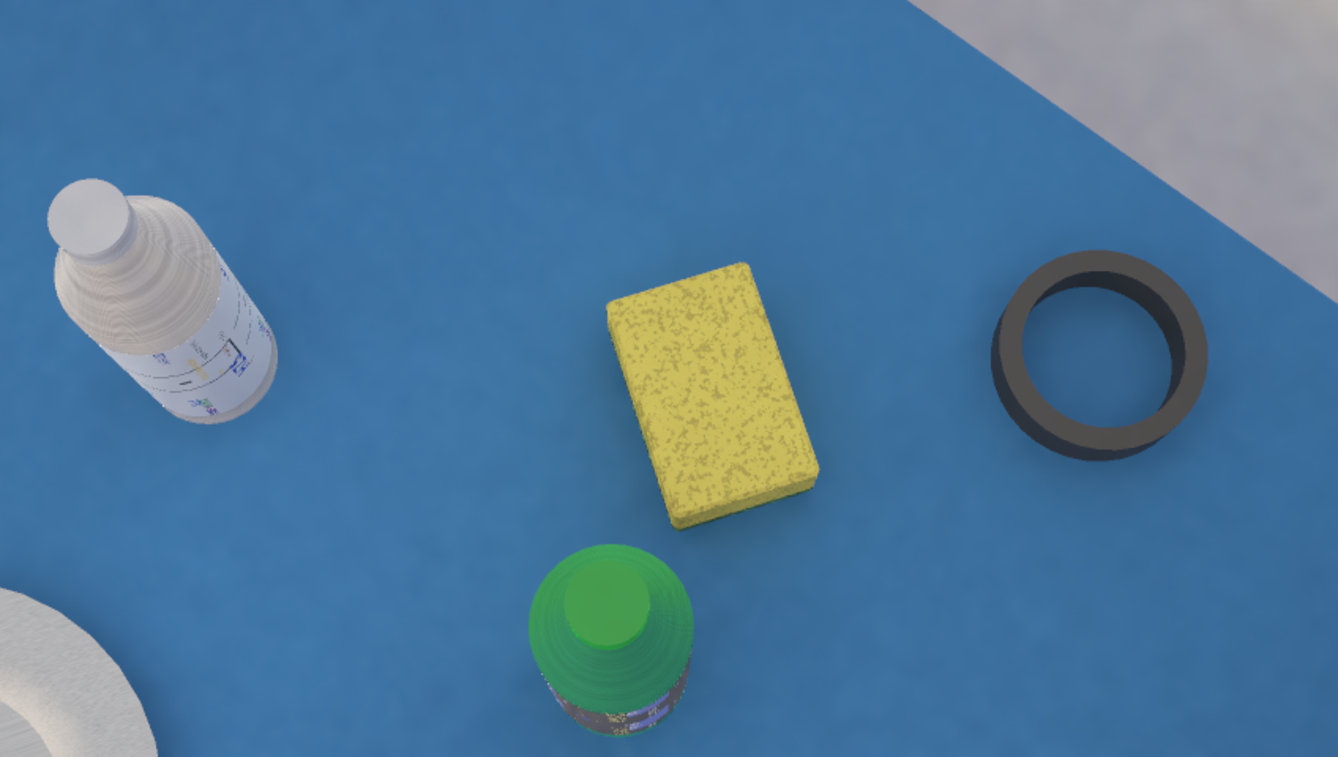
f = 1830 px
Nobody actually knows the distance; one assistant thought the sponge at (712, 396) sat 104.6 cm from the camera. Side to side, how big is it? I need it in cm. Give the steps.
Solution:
Depth: about 82.8 cm
Edge pixels: (638, 419), (784, 372)
Apparent size = sqrt((784 - 638)^2 + (419 - 372)^2) = 153 px
Actual size = depth * apparent size / focal length = 82.8 * 153 / 1830 = 6.9 cm
